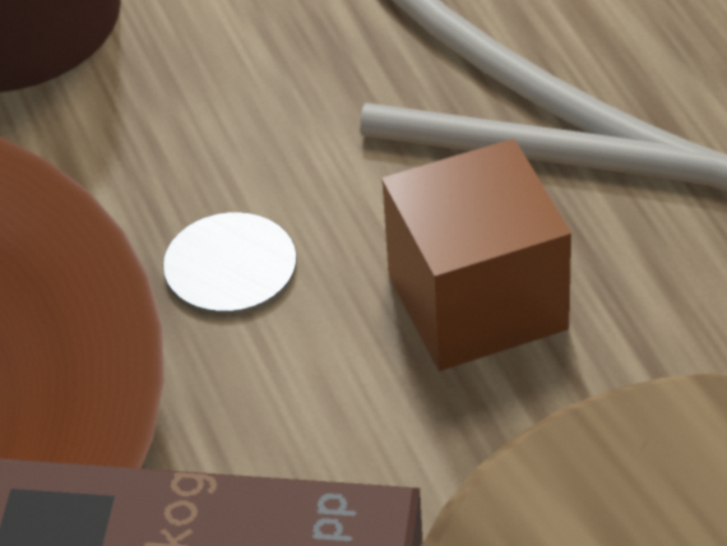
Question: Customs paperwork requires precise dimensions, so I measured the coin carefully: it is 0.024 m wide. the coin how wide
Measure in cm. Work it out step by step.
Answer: Physical size = 2.4 cm (your figure)
No estimate is needed, so the answer is 2.4 cm.
